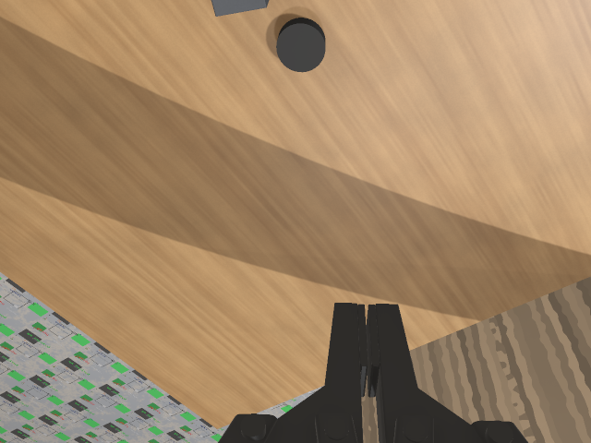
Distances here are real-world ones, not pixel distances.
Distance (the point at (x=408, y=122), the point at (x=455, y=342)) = 49 cm.
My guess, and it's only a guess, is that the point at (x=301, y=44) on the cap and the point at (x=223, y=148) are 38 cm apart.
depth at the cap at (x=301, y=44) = 30 cm.
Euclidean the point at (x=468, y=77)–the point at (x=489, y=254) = 14 cm.
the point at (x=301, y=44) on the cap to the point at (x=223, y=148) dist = 9 cm.
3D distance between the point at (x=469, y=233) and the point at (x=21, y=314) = 157 cm.
